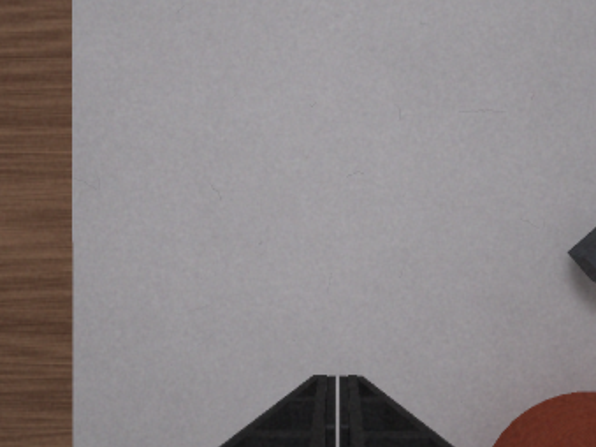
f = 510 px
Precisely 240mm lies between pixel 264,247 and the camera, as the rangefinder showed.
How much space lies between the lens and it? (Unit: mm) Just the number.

240

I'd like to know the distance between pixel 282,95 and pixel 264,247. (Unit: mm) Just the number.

69

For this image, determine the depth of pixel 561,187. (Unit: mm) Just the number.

231

